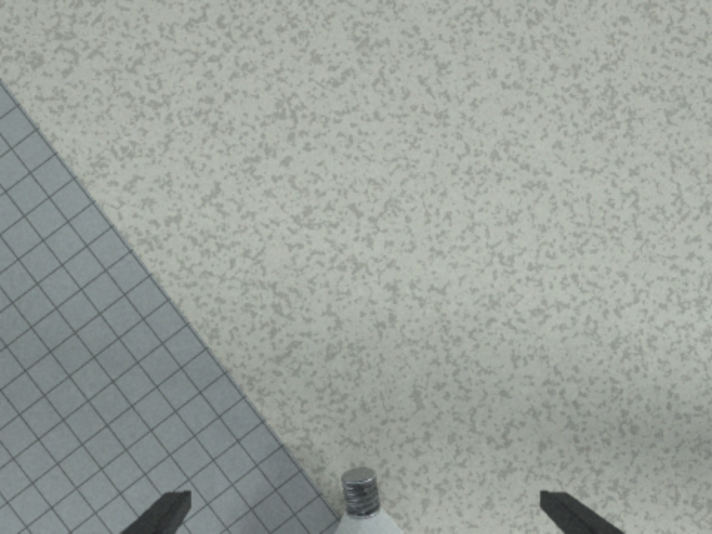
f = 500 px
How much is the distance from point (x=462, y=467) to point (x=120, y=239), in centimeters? 17.1 cm
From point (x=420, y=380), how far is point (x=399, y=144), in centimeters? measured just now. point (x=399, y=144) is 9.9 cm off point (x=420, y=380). 9.9 cm
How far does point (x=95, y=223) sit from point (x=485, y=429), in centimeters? 18.3 cm
